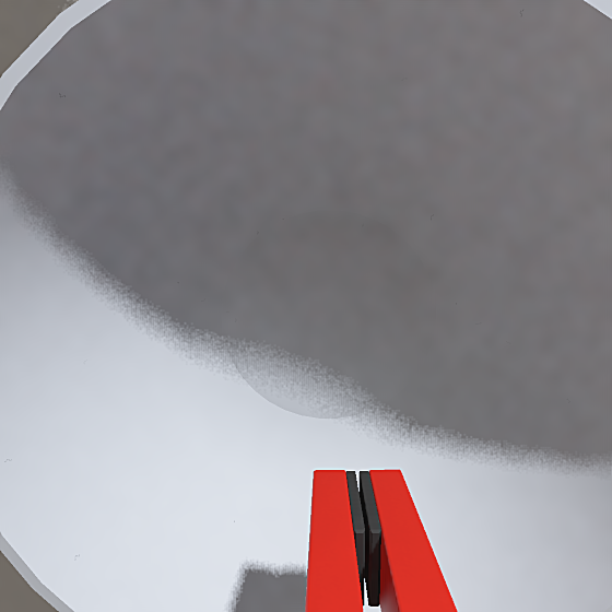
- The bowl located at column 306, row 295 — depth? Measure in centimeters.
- 16 cm.
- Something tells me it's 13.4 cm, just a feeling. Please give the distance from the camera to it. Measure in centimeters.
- 16 cm.
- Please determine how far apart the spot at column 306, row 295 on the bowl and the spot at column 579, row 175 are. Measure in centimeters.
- 8.5 cm.
